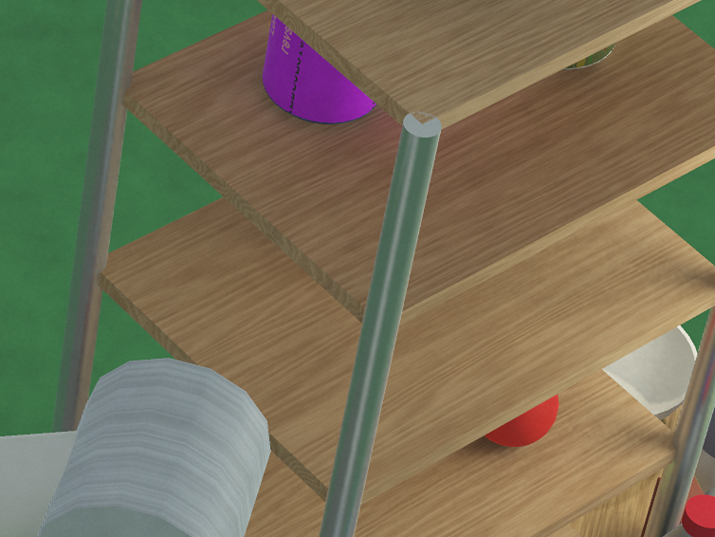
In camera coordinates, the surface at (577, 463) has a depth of 2.57 meters.
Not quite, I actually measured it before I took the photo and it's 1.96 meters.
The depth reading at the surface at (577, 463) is 1.96 meters.
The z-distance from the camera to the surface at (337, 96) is 1.74 meters.
